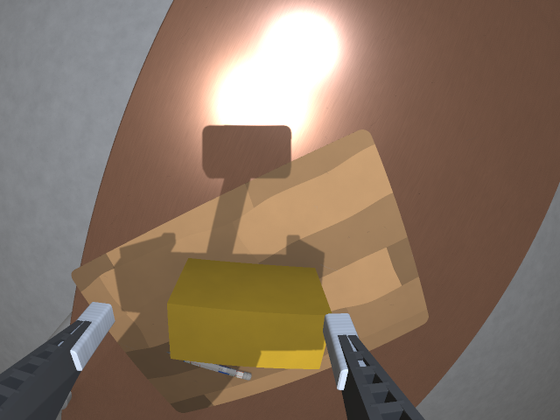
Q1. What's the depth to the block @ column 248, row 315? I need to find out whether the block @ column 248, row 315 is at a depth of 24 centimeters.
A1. 24.5 centimeters

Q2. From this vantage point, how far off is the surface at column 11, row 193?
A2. 94.2 centimeters

